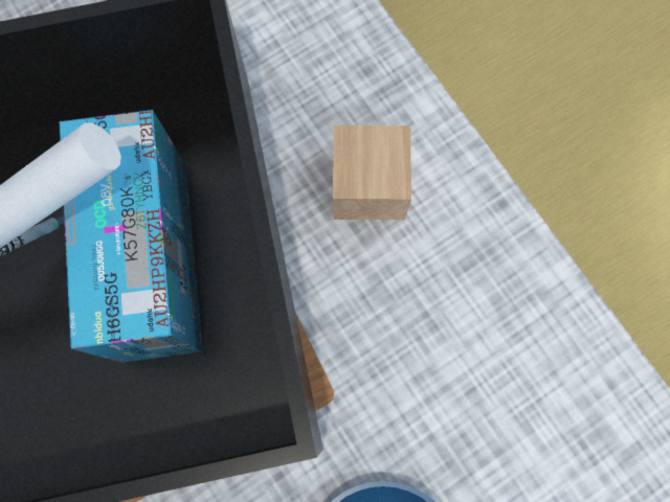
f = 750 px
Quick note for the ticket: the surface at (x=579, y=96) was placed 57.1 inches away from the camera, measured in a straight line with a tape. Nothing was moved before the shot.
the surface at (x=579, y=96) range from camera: 57.1 inches.
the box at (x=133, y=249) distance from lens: 18 inches.
